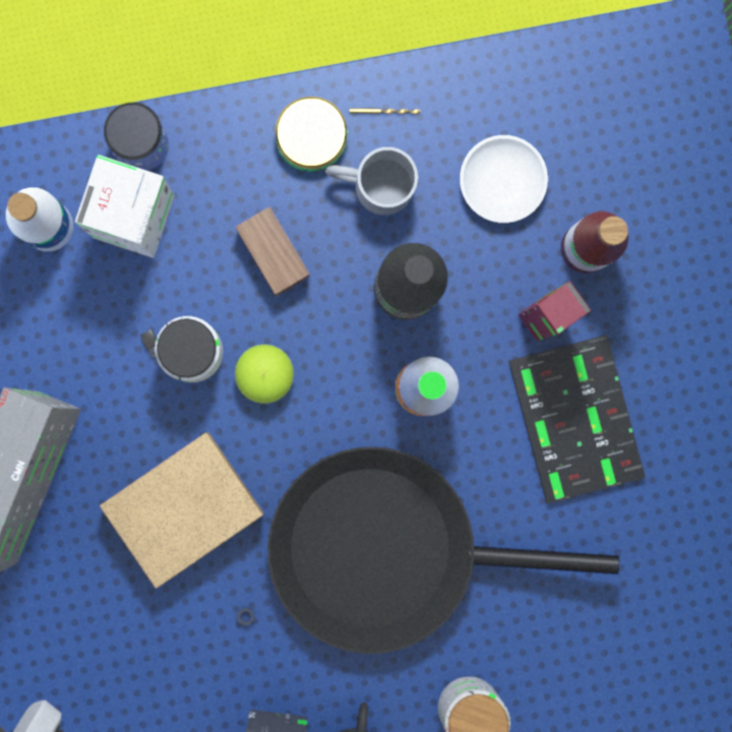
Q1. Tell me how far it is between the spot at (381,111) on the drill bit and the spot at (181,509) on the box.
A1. Approximately 53 cm

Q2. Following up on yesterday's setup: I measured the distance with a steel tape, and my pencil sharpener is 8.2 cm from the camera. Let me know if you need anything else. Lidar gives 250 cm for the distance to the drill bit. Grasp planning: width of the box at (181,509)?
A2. Approximately 15 cm

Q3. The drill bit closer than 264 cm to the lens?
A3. Yep

